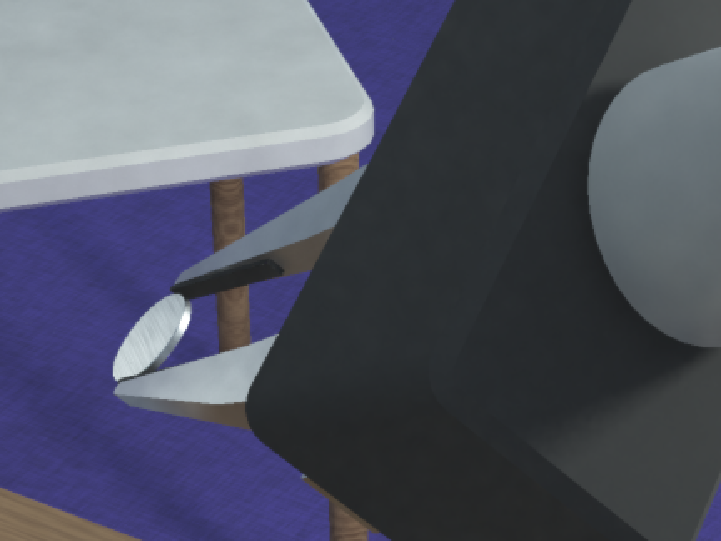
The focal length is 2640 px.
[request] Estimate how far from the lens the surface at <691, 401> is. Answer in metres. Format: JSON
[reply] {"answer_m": 0.433}
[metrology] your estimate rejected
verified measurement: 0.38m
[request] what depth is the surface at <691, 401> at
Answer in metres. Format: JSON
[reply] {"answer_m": 0.38}
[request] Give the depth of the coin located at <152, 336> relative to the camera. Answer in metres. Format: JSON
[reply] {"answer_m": 0.512}
